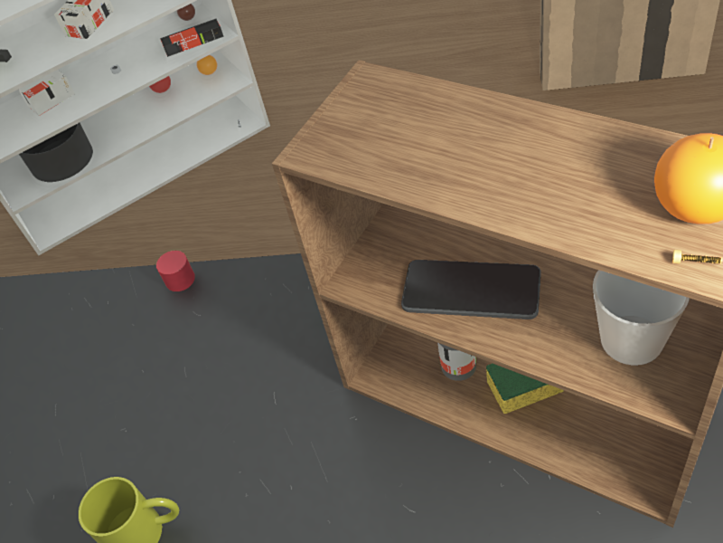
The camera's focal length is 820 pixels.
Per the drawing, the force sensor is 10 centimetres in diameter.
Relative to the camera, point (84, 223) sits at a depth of 258 centimetres.
